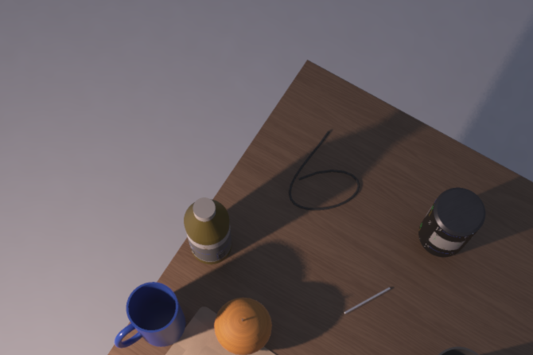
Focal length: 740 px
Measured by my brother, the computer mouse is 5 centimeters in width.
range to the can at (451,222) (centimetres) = 104
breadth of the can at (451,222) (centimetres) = 7
